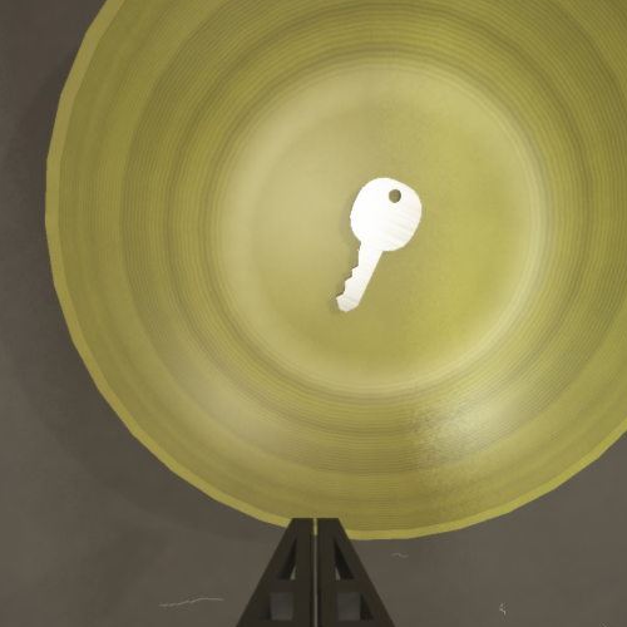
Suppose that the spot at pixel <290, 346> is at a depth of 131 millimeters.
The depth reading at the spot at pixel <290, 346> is 131 millimeters.
